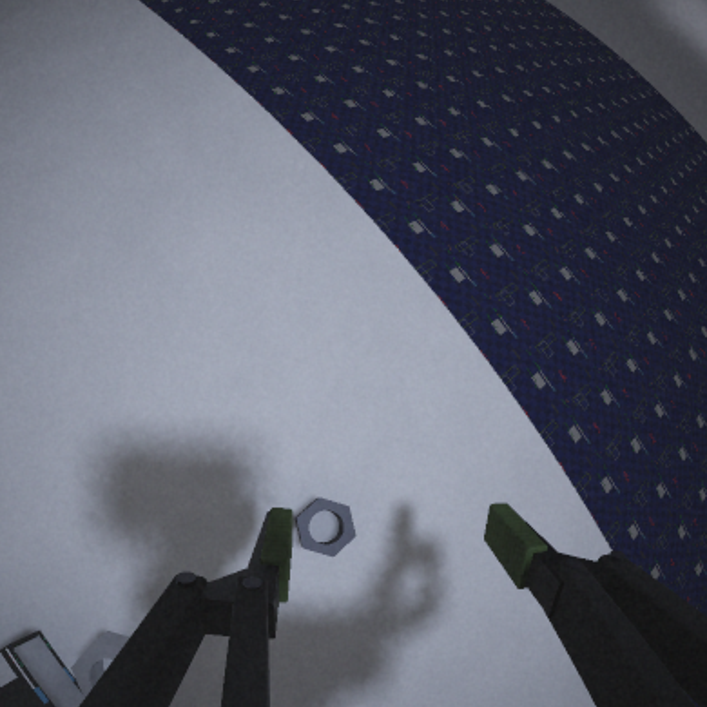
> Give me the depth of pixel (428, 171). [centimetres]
156.3 centimeters
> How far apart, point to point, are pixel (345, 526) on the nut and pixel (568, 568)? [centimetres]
12.1 centimeters
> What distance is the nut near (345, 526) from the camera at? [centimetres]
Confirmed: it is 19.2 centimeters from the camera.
19.2 centimeters
